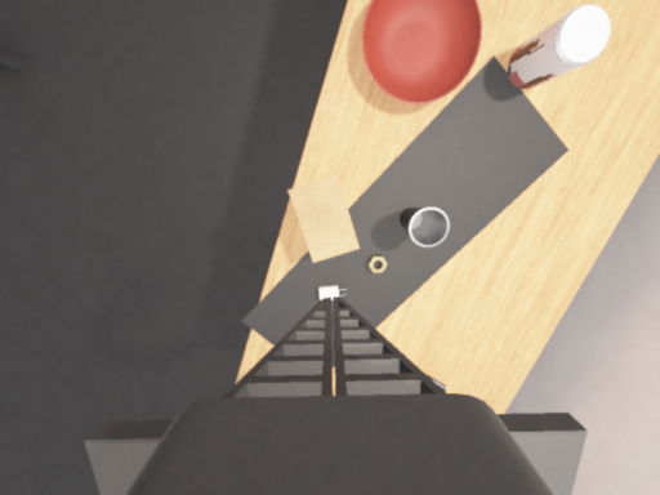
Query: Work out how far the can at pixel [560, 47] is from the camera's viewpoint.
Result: about 37.5 centimeters
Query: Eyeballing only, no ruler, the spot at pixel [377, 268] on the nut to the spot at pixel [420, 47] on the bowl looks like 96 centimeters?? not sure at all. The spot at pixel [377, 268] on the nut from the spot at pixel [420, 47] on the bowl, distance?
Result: about 39.9 centimeters
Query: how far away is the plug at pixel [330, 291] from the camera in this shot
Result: about 55.4 centimeters
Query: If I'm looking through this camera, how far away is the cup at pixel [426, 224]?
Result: about 51.9 centimeters
